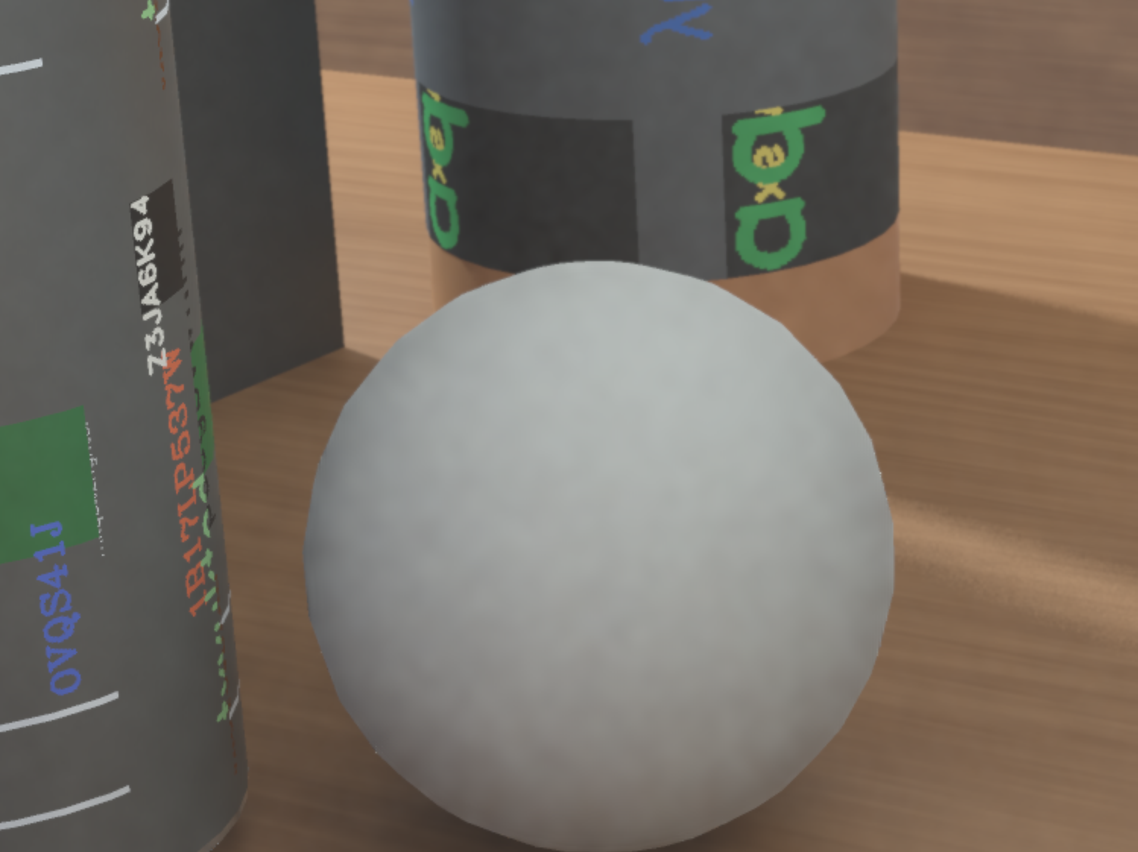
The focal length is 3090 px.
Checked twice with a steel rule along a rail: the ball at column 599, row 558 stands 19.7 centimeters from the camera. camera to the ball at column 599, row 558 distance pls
Seen from the camera, the ball at column 599, row 558 lies at a depth of 19.7 centimeters.
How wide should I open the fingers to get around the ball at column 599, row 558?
The width across the ball at column 599, row 558 works out to 4 centimeters.
